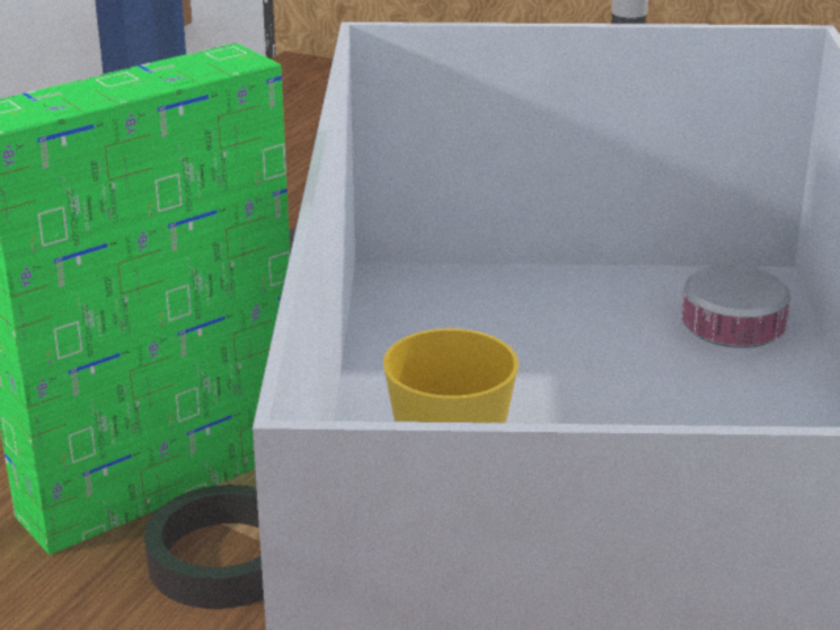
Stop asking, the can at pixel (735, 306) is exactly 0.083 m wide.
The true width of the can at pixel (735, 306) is 0.083 m.
